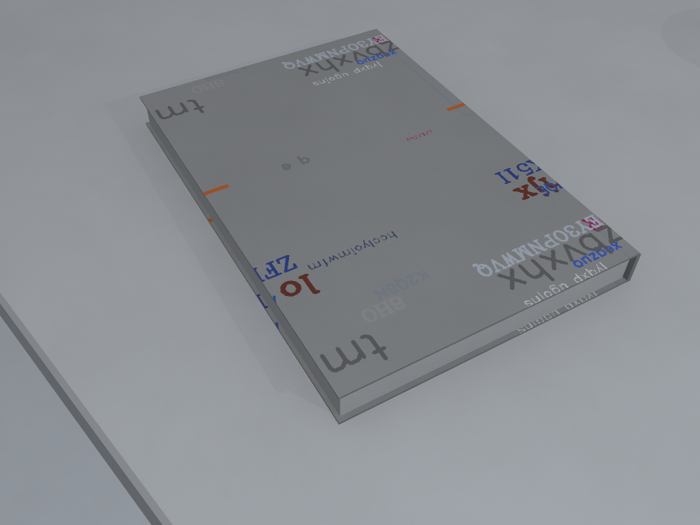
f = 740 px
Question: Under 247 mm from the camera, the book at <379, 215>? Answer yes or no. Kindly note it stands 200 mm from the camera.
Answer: Yes.

